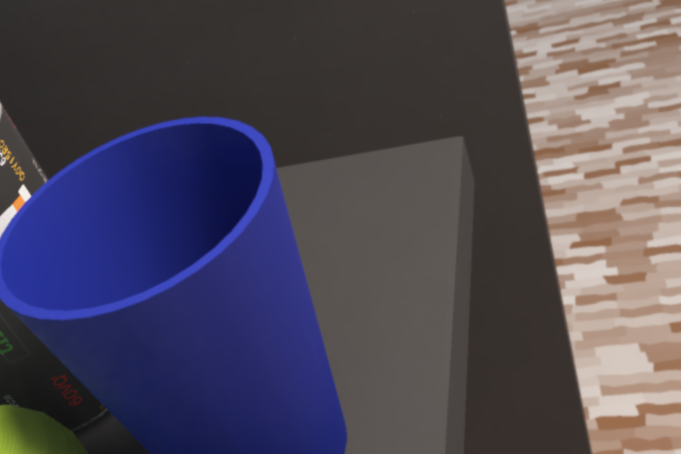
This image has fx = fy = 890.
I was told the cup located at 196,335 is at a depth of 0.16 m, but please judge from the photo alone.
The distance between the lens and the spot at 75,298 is 0.261 m.
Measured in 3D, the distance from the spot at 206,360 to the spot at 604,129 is 1.388 m.
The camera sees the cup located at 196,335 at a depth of 0.213 m.
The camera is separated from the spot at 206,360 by 0.22 m.
